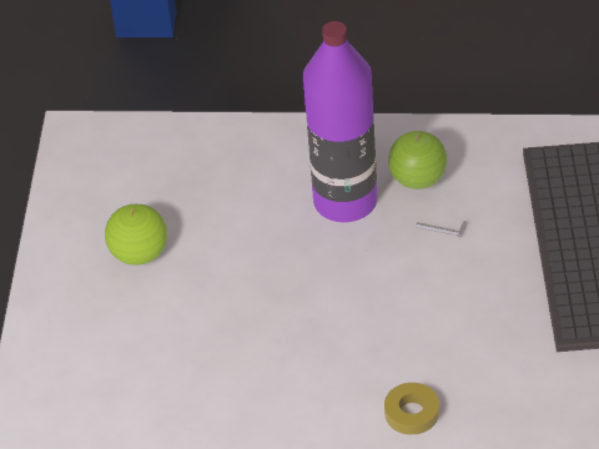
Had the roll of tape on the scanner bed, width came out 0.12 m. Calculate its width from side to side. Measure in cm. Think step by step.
Real size = 12.0 cm (your figure)
No estimate is needed, so the answer is 12.0 cm.
